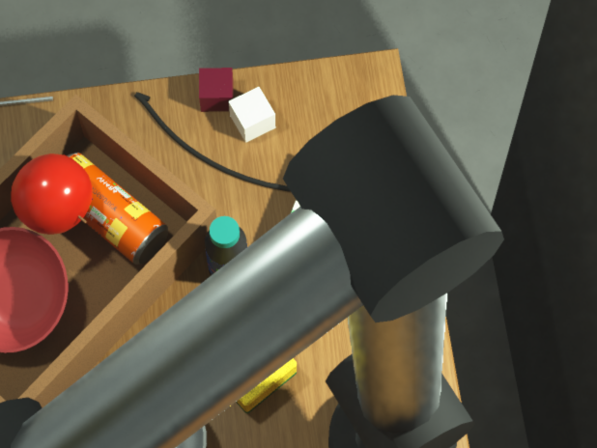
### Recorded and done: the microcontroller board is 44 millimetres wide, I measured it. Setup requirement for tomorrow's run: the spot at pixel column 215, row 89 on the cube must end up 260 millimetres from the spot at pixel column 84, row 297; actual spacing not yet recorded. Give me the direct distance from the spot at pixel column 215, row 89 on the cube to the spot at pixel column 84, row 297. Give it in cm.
26.8cm

